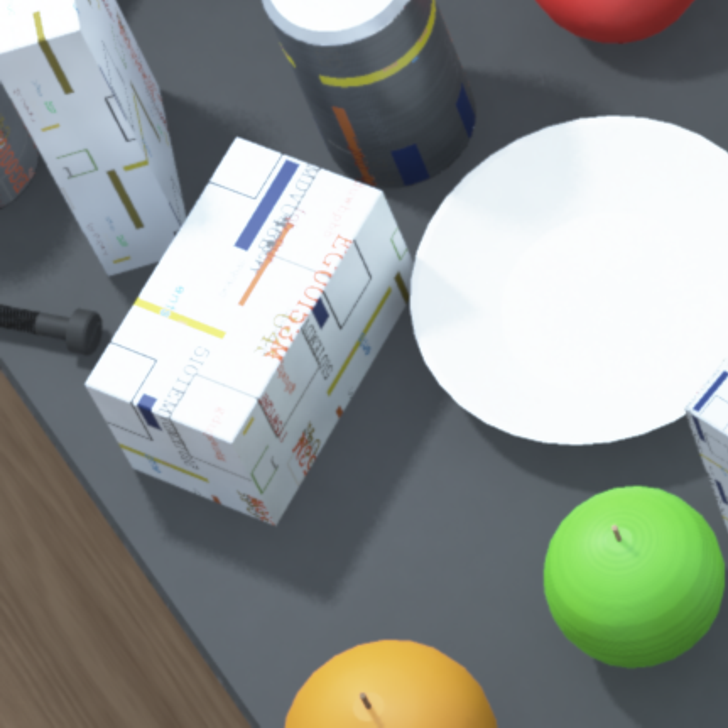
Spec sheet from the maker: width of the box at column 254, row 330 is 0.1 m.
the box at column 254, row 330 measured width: 0.1 m
